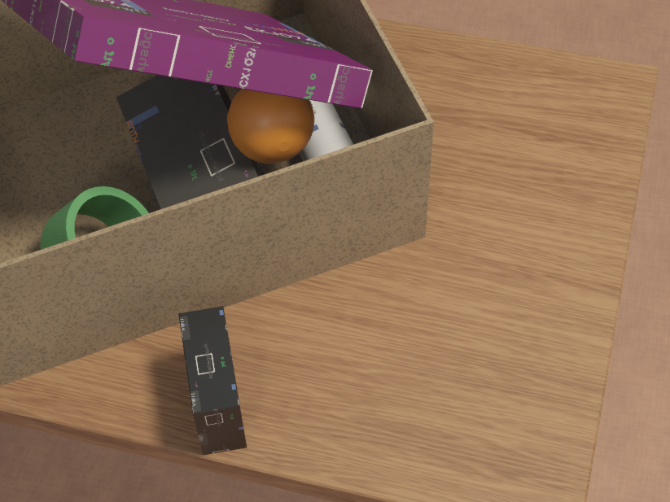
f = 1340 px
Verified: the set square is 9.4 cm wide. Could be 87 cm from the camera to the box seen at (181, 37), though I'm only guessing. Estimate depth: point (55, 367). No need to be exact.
116 cm.

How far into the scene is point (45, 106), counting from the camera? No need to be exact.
131 cm.

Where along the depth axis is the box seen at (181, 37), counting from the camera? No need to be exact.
101 cm.

